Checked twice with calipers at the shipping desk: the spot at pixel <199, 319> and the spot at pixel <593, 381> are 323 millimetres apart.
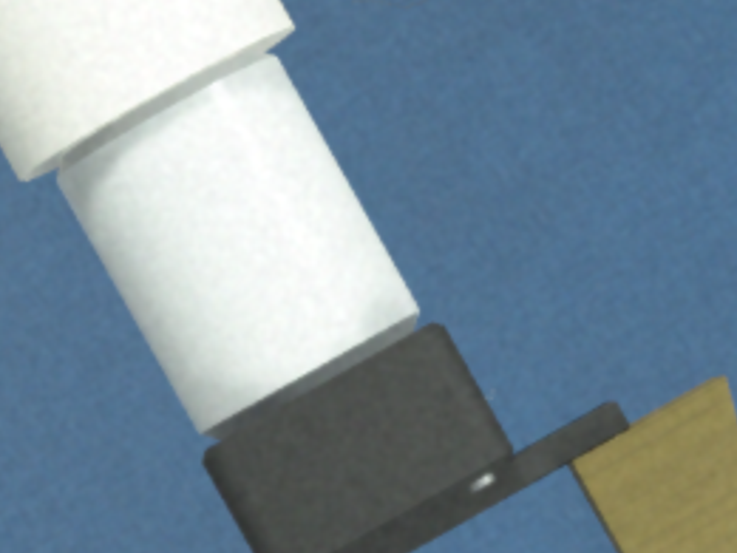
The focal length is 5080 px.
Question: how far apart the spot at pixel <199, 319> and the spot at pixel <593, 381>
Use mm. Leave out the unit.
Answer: 323

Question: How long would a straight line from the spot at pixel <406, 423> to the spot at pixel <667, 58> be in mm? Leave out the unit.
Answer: 357

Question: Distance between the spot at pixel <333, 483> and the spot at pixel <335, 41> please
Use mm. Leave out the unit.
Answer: 356

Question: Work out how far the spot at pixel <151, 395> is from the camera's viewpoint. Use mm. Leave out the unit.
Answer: 1087

